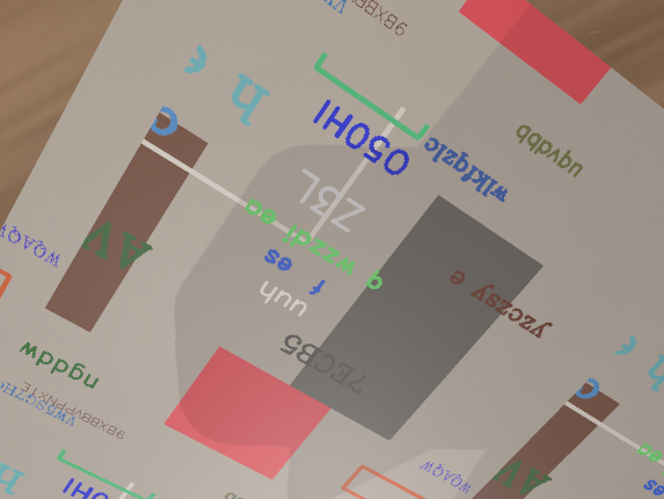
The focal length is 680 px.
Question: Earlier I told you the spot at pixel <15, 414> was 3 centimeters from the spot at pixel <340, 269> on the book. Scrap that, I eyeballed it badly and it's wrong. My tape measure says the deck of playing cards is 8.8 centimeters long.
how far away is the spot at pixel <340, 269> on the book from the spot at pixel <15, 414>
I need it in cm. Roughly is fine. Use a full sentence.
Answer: From the spot at pixel <340, 269> on the book to the spot at pixel <15, 414> it is 8 centimeters.

